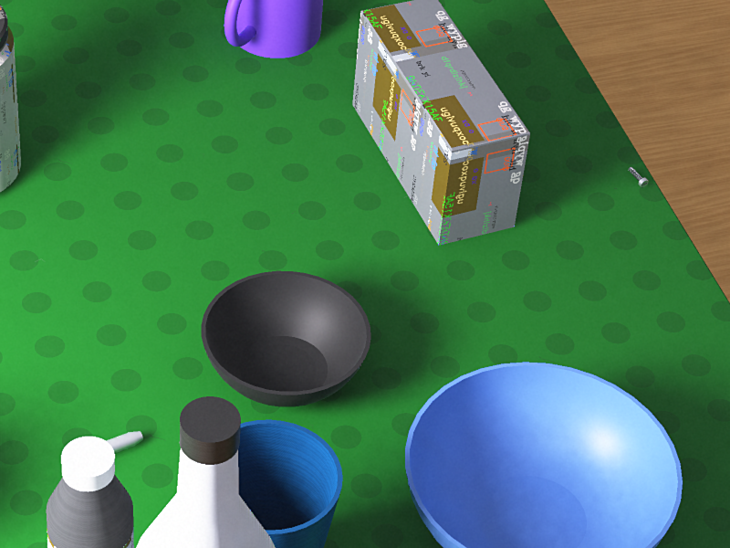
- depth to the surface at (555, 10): 122.2 in.
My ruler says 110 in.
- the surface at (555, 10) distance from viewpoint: 110 in.
